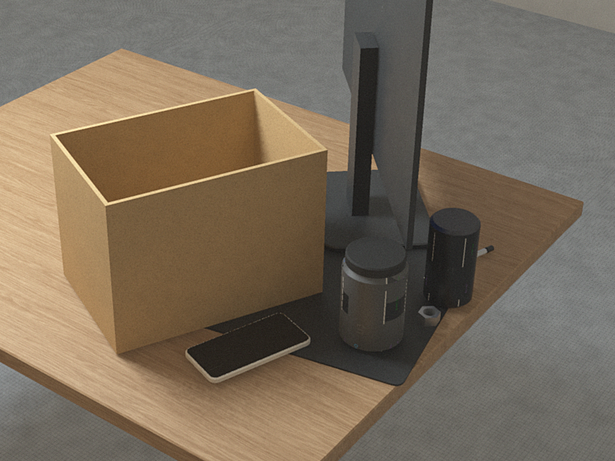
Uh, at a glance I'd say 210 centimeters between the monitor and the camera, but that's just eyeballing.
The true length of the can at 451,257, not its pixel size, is 13 centimeters.
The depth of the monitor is 163 centimeters.
